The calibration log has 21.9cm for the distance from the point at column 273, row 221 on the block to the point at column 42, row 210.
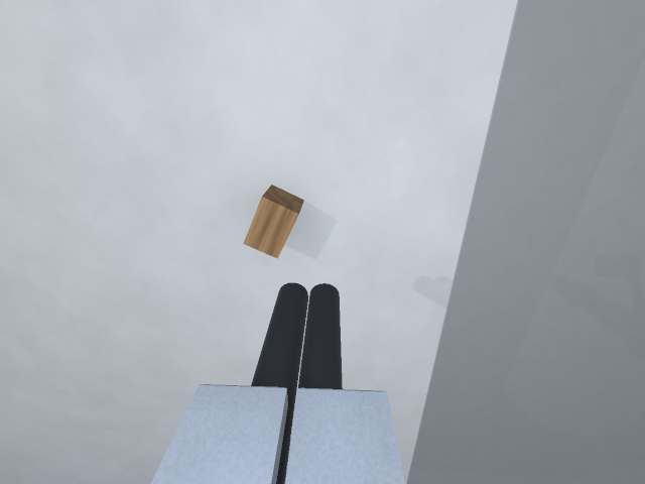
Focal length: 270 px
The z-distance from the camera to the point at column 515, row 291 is 129.9cm.
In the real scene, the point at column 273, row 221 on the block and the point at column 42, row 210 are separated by 21.9cm, point to point.
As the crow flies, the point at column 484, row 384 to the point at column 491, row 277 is 77.3cm.
